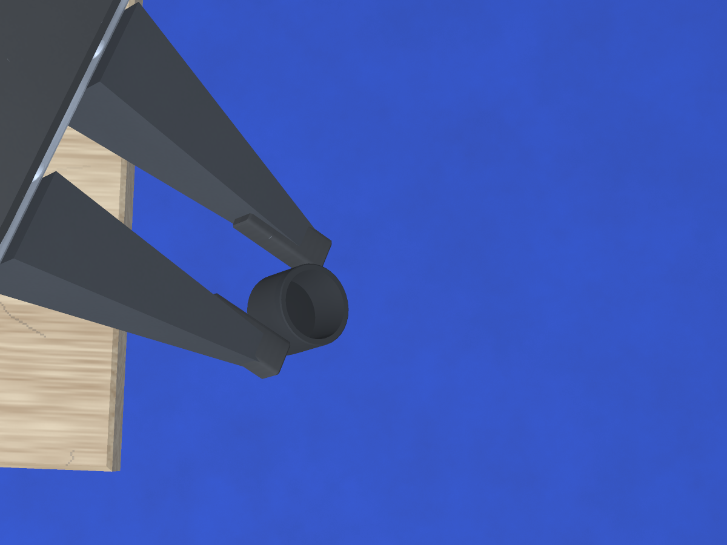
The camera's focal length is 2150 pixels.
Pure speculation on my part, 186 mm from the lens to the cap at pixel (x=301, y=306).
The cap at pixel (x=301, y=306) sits 528 mm from the camera.
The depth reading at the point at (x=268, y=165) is 1763 mm.
